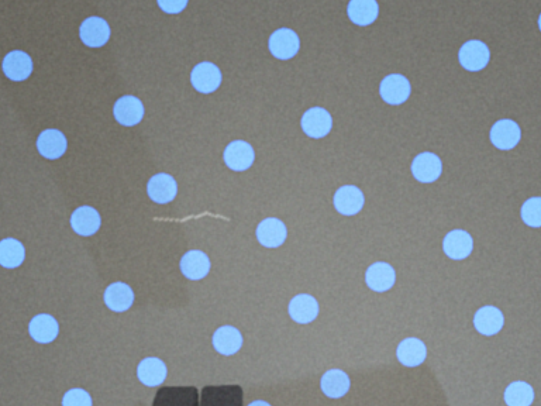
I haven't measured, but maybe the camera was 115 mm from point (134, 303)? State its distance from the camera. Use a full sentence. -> In camera coordinates, point (134, 303) has a depth of 156 mm.
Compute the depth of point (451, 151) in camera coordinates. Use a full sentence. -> Relative to the camera, point (451, 151) sits at a depth of 158 mm.
